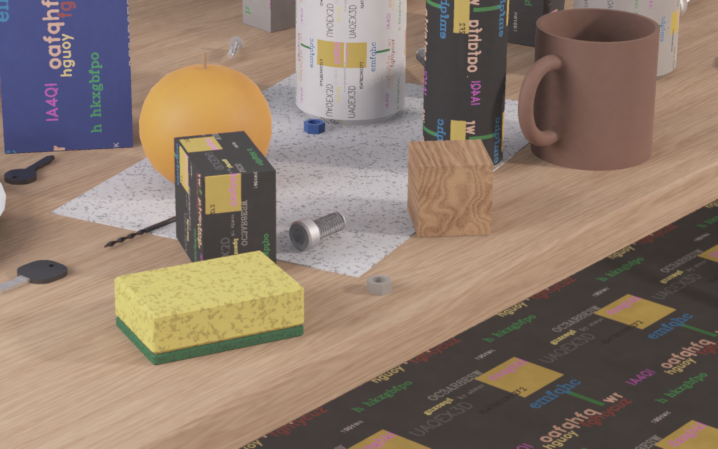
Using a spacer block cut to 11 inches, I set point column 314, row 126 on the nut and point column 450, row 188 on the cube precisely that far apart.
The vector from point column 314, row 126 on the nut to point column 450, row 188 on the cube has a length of 11 inches.
